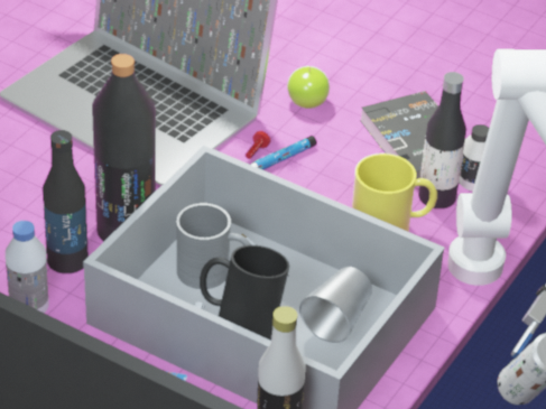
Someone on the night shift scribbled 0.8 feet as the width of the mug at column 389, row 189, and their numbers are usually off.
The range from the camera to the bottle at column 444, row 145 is 8.7 feet.
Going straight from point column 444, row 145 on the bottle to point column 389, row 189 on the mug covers 0.4 feet.
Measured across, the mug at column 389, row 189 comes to 0.4 feet.
